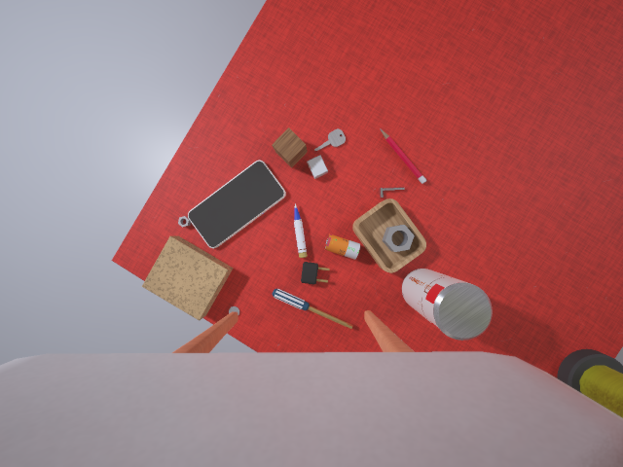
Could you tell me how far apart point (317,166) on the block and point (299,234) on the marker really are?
4.3 in

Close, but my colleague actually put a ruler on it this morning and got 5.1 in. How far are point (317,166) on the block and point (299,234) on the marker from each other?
5.1 in

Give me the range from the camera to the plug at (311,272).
18.4 in

